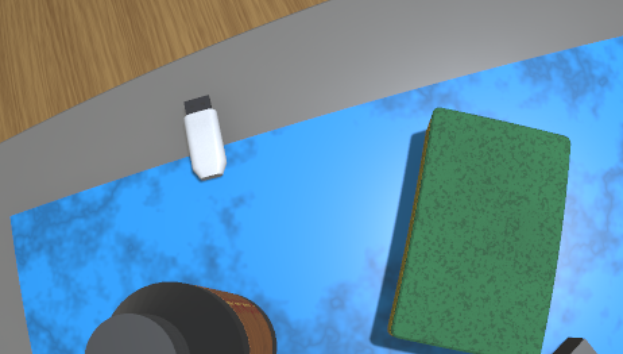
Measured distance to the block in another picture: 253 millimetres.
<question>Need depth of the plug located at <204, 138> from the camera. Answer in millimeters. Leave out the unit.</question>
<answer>277</answer>
